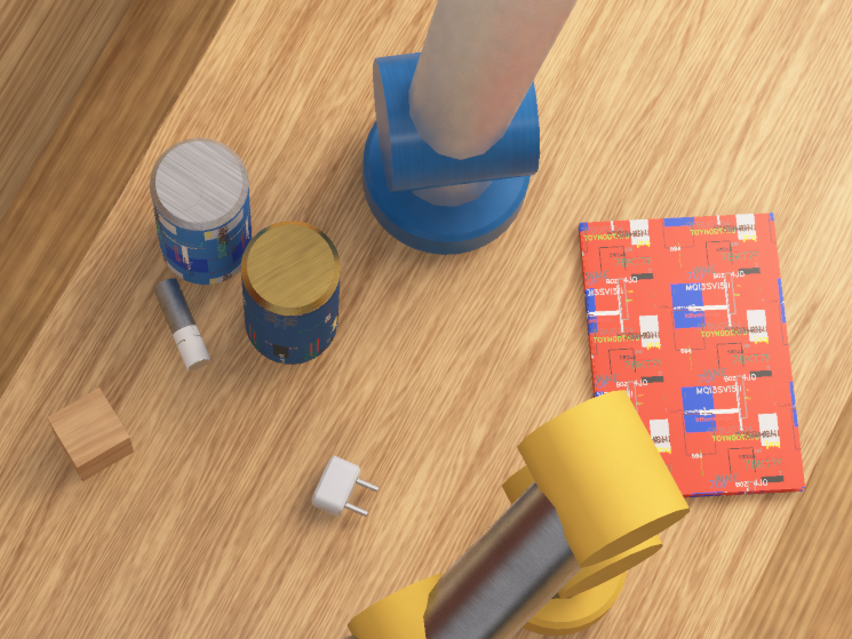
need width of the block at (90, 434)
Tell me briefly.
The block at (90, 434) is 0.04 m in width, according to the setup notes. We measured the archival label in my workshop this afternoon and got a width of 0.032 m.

0.04 m

